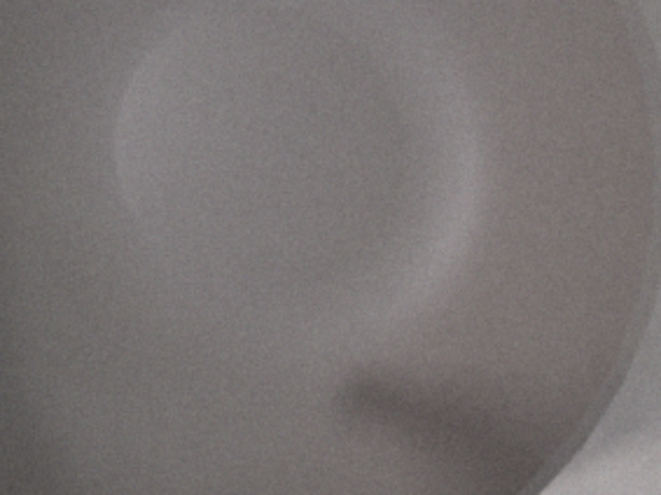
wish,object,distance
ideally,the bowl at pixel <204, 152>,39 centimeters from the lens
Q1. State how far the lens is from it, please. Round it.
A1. 18 centimeters

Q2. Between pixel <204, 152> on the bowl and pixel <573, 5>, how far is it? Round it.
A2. 9 centimeters

